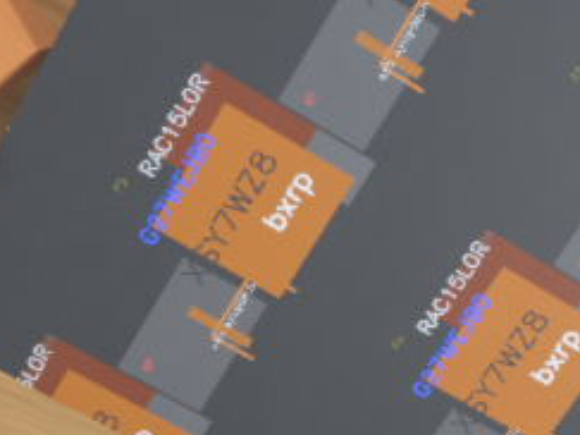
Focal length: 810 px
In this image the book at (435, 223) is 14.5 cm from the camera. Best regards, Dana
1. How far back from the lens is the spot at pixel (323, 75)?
13.8 cm
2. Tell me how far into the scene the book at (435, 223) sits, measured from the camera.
14.5 cm
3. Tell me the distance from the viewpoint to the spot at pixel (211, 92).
13.9 cm
